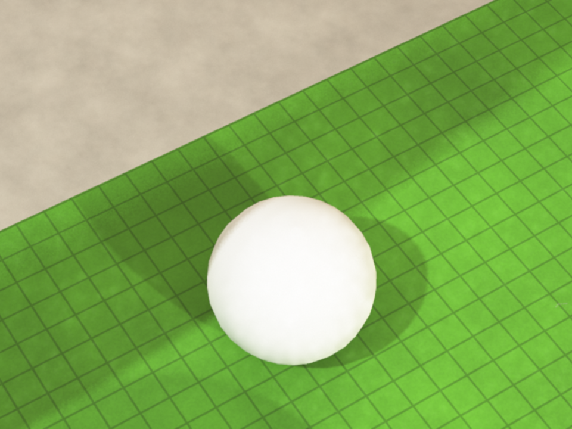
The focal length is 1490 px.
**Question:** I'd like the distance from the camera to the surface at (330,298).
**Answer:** 400 mm from the camera.

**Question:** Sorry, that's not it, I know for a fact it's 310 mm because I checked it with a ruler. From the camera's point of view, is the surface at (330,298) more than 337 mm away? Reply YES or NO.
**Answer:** NO

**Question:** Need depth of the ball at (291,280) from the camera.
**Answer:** It's 308 mm away.

